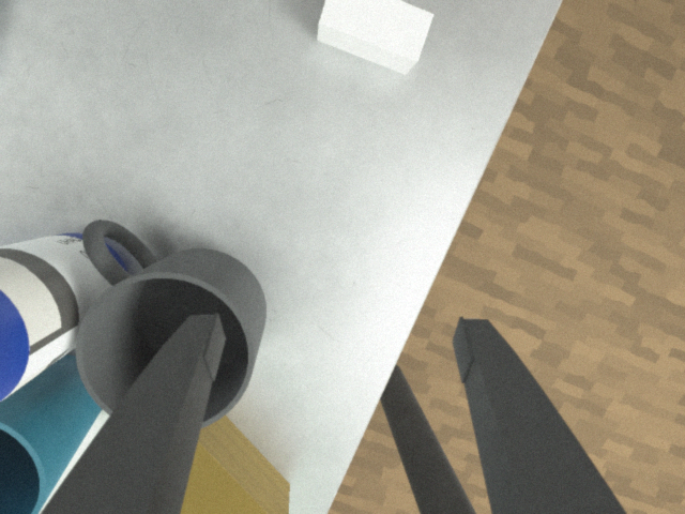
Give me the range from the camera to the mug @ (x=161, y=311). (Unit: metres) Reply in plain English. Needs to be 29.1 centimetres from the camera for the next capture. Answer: Looks like 0.284 m.
